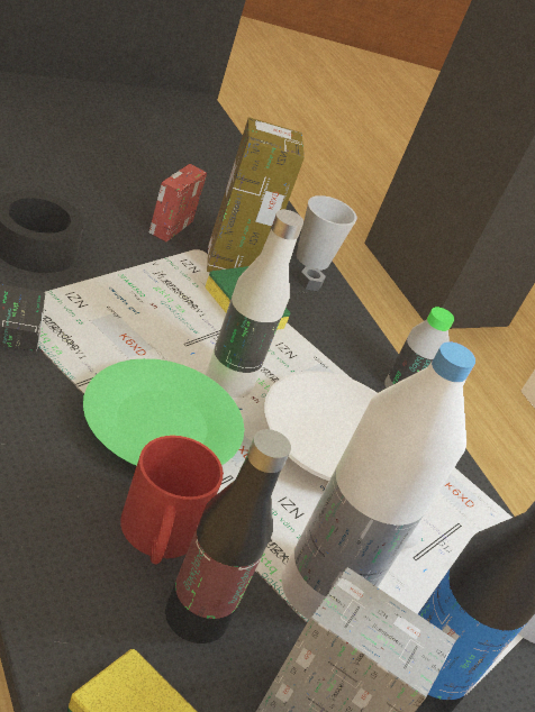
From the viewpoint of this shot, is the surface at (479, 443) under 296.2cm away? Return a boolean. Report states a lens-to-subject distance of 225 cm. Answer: True
